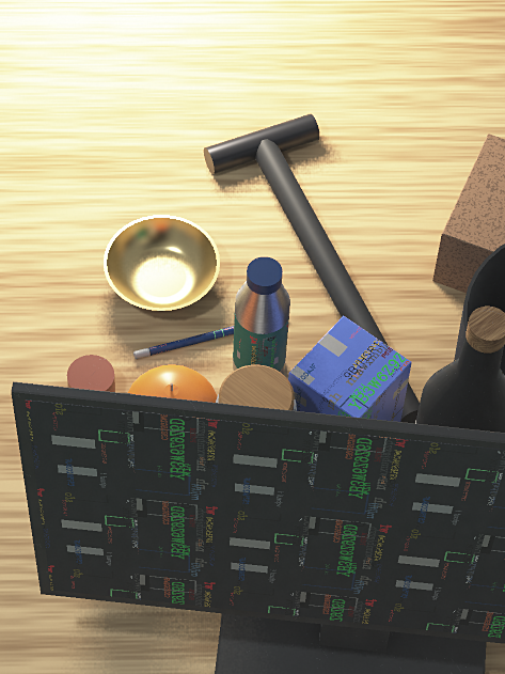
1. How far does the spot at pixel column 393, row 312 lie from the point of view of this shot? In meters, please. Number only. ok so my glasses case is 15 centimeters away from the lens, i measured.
1.78
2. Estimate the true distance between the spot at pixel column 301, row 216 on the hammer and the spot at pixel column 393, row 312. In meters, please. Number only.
0.12
